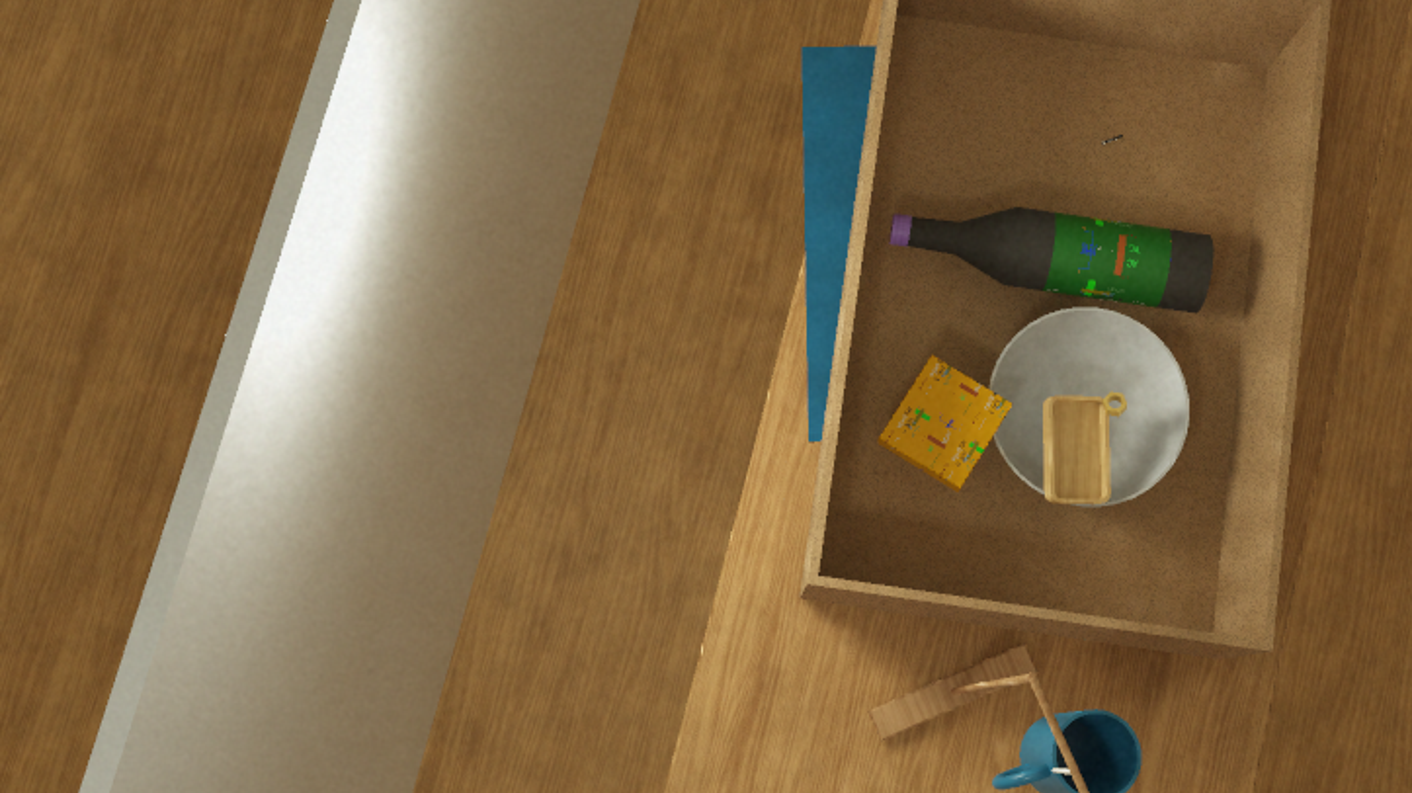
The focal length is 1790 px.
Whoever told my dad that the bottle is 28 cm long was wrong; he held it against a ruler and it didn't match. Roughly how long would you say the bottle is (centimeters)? 30
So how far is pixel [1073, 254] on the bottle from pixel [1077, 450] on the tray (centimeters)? 18
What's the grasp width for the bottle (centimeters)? 7
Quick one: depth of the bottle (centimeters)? 168
